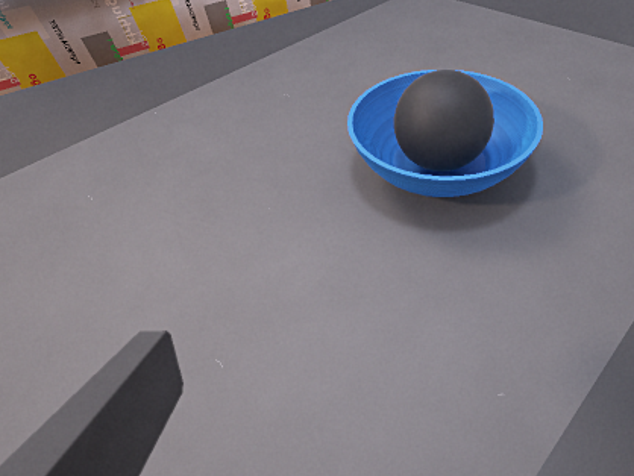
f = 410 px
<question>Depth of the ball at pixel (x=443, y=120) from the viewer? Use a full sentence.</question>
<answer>Seen from the camera, the ball at pixel (x=443, y=120) lies at a depth of 21 centimeters.</answer>
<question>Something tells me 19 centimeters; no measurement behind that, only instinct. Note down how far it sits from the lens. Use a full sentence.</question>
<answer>The distance from the camera to the ball at pixel (x=443, y=120) is 21 centimeters.</answer>
